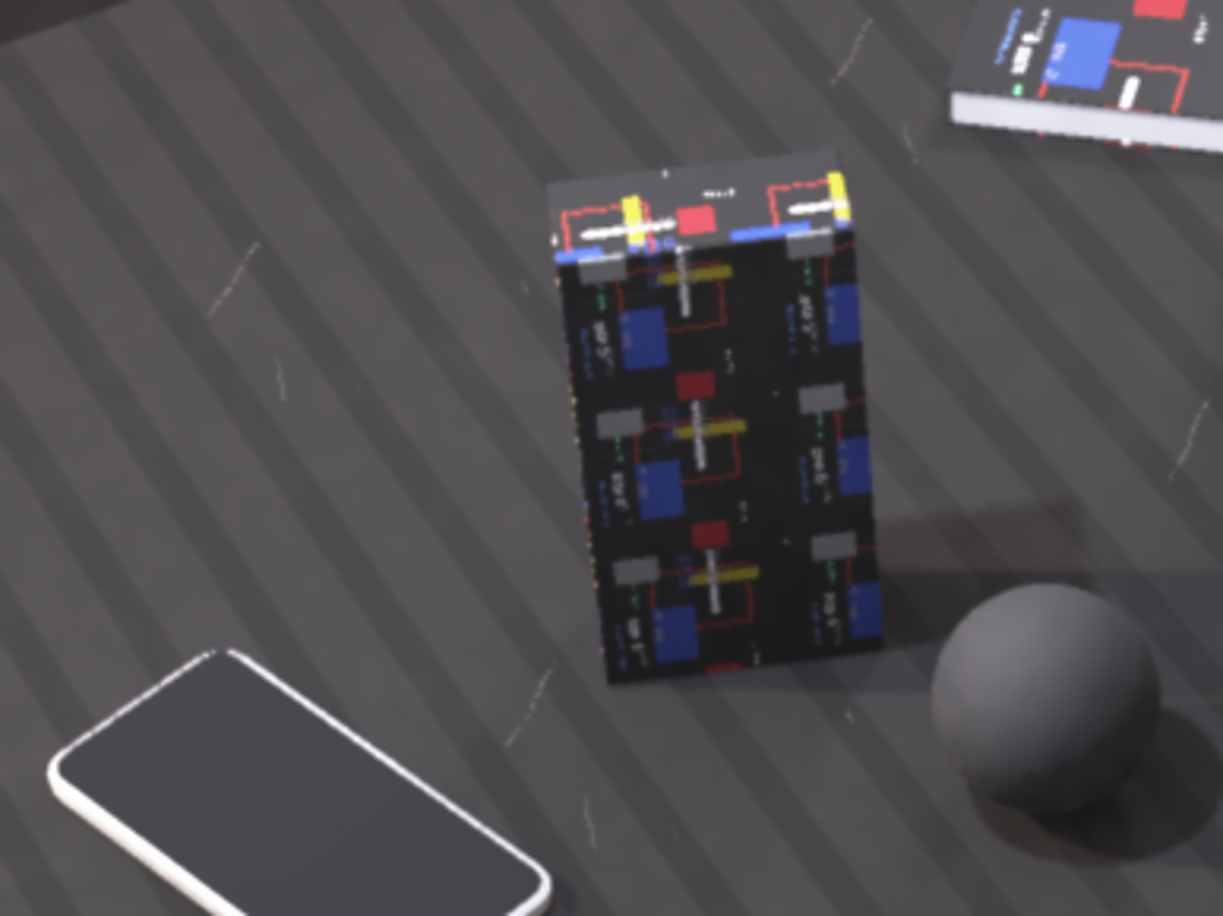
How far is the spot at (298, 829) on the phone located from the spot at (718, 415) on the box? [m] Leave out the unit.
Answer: 0.18
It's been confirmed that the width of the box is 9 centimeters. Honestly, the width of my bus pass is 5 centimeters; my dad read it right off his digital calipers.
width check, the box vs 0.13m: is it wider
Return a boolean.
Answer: false
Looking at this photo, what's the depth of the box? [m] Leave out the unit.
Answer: 1.76
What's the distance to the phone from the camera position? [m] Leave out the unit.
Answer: 1.78
